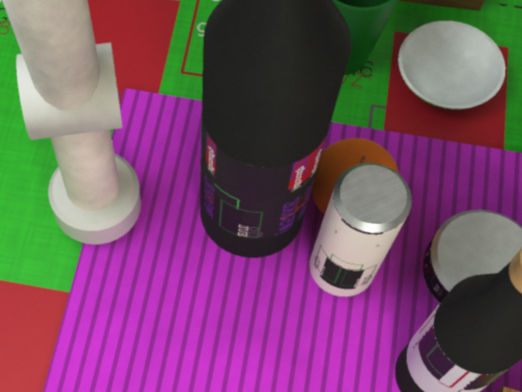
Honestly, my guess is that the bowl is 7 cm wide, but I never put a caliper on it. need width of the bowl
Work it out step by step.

Depth ≈ 75.3 cm
Edges: (399, 64), (504, 64)
Apparent span = 504 - 399 = 105 px
Focal length ≈ 840 px
True span = depth · apparent span / focal length = 75.3 · 105 / 840 = 9.4 cm
